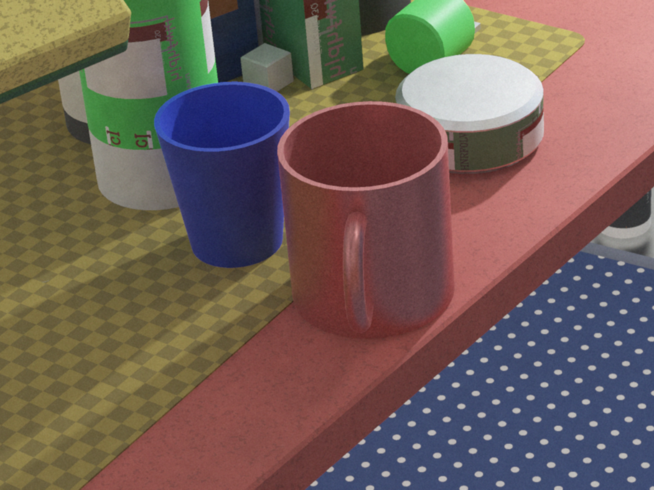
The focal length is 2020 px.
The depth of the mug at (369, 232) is 98.9 centimeters.
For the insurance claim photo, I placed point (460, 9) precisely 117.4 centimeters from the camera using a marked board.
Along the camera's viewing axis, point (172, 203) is 108.3 centimeters out.
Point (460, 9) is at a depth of 117.4 centimeters.
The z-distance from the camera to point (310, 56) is 116.7 centimeters.
